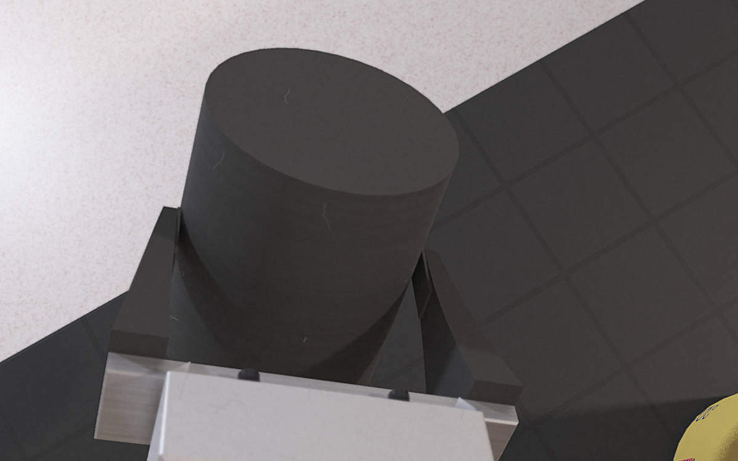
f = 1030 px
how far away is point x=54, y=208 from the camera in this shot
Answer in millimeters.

1177

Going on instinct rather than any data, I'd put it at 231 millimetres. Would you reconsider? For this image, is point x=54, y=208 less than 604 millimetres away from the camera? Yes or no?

no

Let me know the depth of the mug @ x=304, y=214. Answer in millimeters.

245

